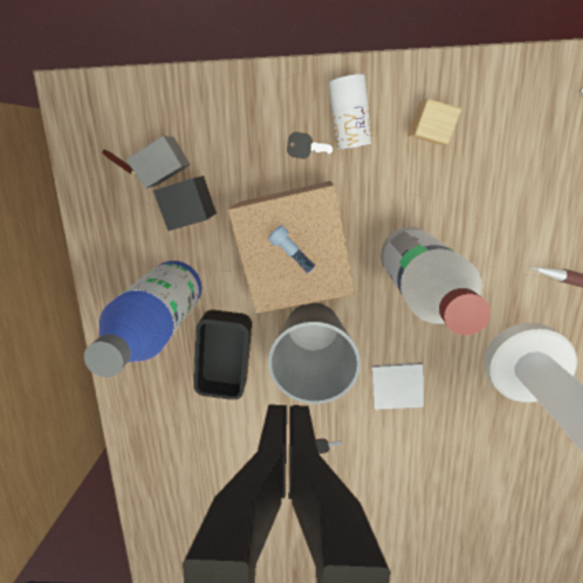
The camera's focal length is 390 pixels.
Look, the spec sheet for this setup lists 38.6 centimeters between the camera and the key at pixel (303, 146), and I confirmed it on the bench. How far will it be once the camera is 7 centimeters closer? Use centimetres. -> 31.6 centimeters
